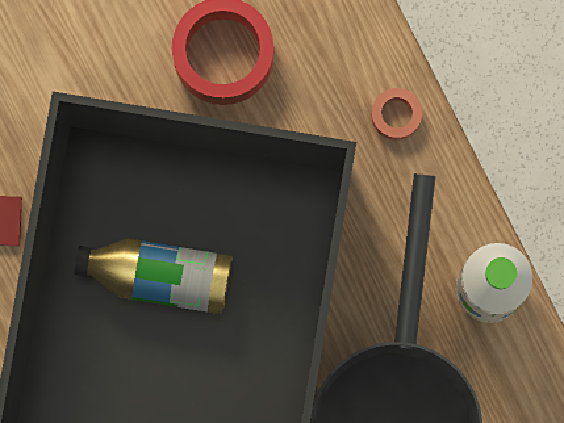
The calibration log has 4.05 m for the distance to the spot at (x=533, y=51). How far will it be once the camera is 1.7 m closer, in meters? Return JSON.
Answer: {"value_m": 2.35}
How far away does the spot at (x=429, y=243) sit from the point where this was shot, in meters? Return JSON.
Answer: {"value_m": 3.07}
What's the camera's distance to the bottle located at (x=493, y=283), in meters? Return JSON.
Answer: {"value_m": 2.9}
